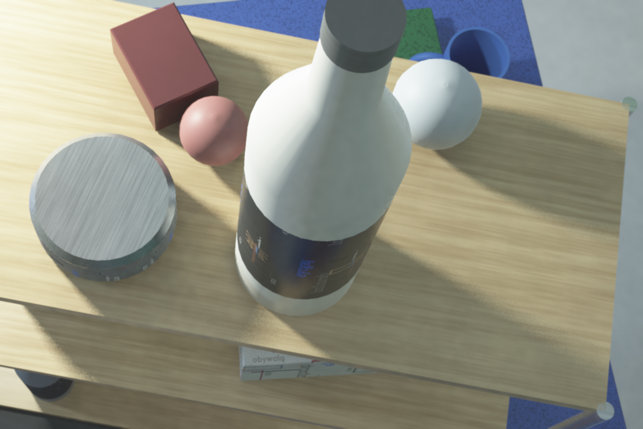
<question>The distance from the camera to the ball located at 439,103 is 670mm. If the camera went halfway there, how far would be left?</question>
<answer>335mm.</answer>
